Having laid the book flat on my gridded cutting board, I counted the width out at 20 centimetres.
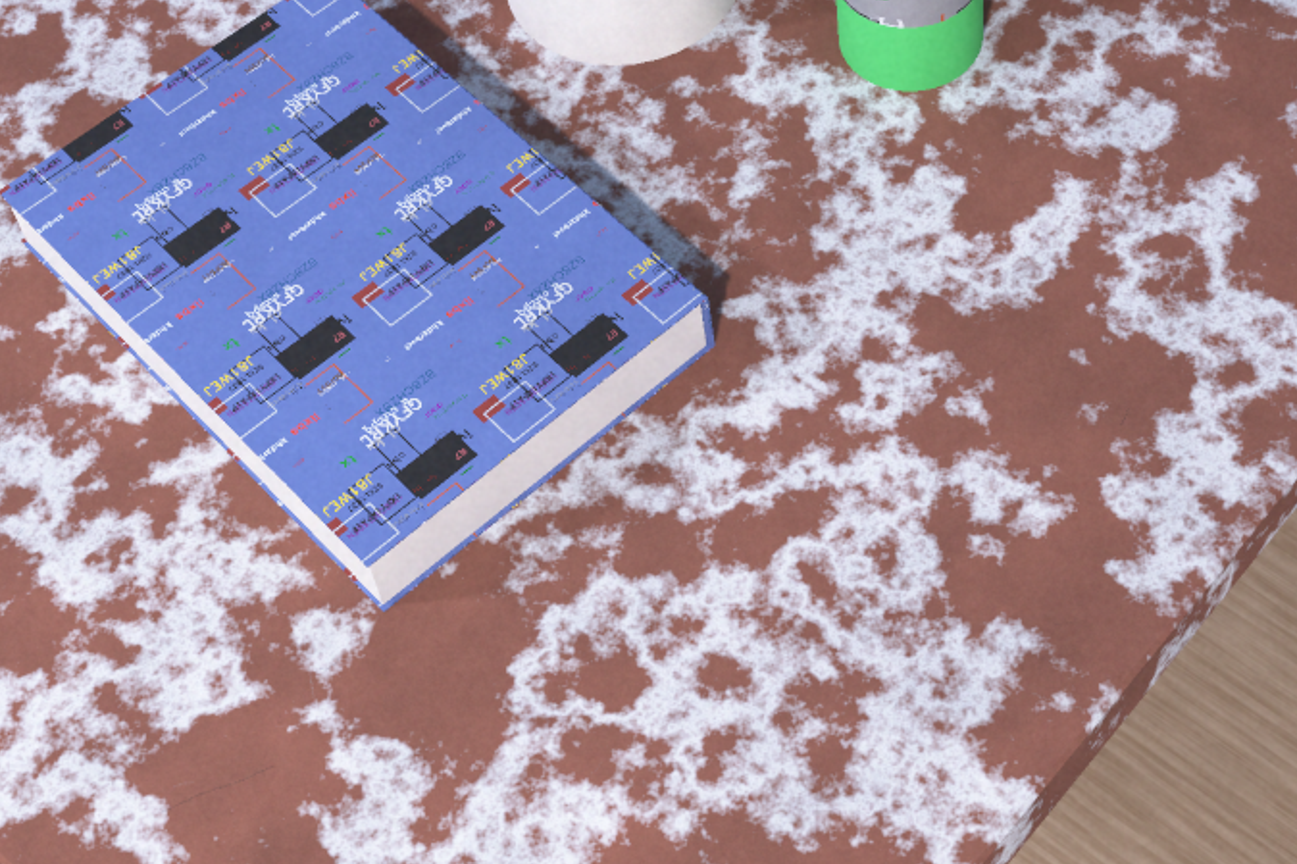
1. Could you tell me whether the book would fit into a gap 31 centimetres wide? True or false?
True
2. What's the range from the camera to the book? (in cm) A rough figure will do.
126 centimetres
